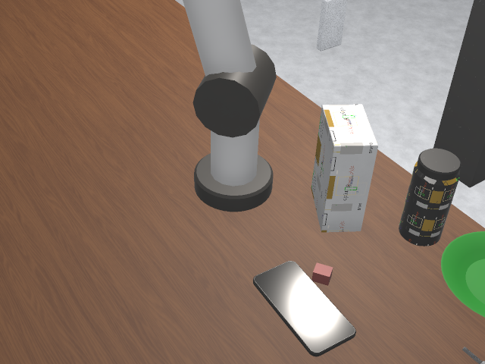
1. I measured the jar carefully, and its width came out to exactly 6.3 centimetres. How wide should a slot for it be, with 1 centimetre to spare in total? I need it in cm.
7.3 centimetres
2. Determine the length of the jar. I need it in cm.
roughly 15.2 centimetres
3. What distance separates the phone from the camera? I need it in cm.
roughly 89 centimetres
